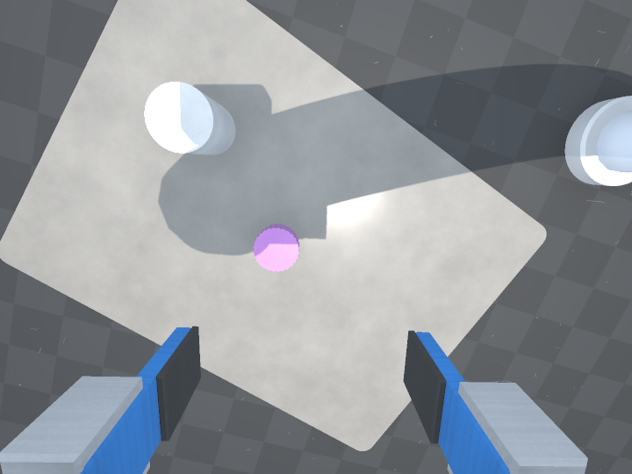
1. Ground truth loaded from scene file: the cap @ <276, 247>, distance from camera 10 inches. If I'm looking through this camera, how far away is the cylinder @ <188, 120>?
7.3 inches.
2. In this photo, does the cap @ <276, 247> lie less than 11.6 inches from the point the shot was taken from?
Yep.
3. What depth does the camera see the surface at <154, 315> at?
11.1 inches from the camera.
